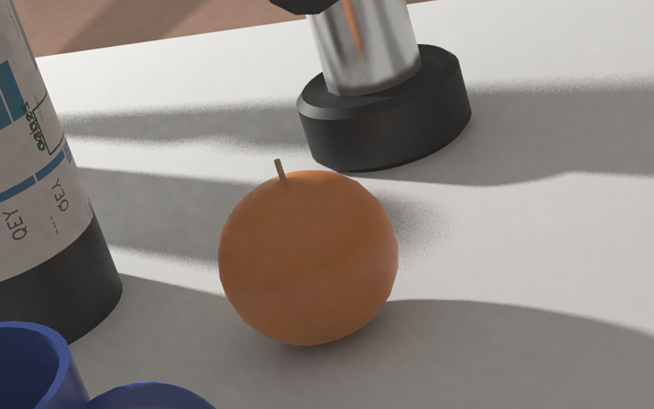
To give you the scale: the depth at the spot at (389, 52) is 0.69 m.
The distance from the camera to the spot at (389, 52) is 0.69 m.
